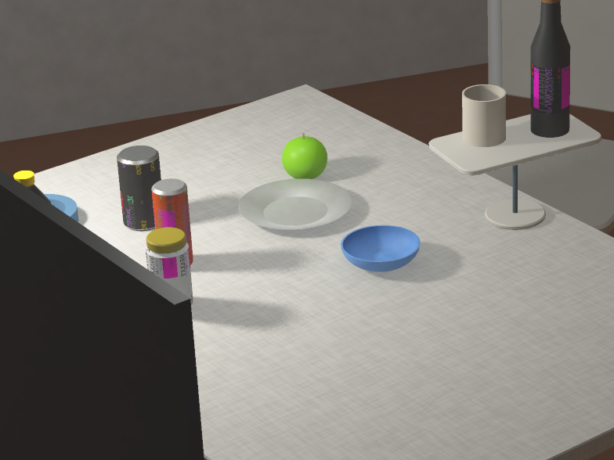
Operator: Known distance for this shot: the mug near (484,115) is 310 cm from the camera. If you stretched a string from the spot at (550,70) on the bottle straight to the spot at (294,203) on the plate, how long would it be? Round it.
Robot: 47 cm.
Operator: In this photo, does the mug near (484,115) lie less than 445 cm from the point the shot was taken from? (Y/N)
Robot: Y.
